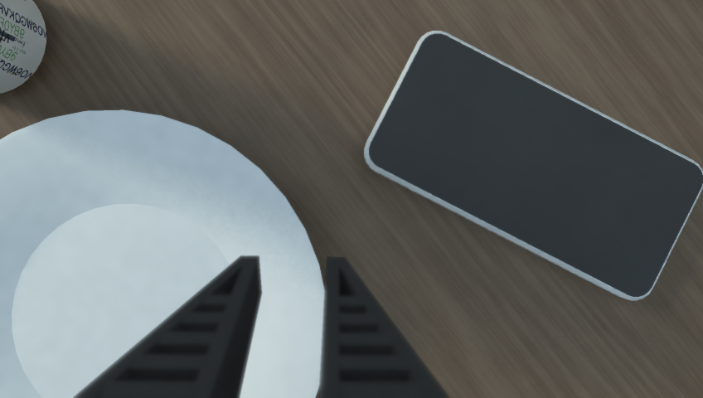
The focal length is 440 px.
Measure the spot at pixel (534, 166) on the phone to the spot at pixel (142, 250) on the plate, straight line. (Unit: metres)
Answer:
~0.185 m
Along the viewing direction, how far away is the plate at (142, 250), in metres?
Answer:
~0.202 m
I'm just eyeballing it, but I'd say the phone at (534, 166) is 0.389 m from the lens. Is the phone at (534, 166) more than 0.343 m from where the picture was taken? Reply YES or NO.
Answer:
NO
